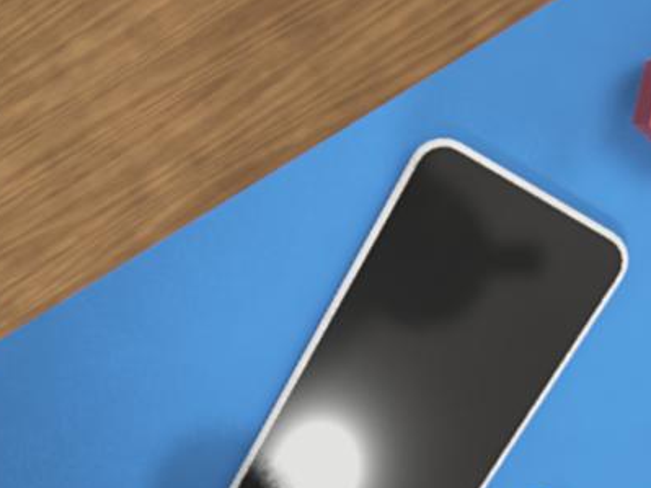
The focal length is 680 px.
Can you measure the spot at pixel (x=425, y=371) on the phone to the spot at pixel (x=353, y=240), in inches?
1.9 inches
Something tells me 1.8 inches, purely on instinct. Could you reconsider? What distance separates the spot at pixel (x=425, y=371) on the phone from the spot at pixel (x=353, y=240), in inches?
1.9 inches
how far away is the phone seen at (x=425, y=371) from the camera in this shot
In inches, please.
8.4 inches
